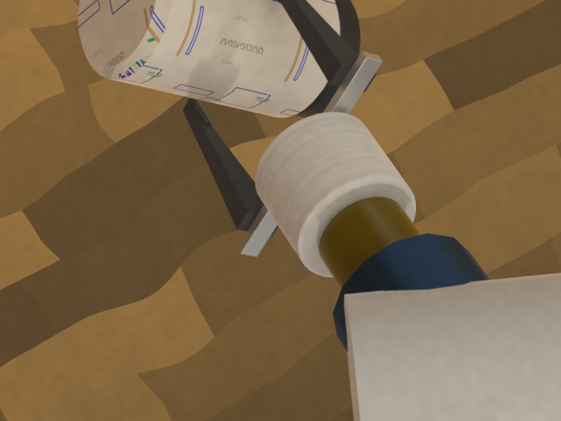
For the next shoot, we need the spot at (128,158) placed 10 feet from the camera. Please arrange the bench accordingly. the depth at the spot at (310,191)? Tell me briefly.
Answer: The scene depth at the spot at (310,191) is 4.8 feet.
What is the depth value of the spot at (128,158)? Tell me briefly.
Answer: The spot at (128,158) sits 8 feet from the camera.
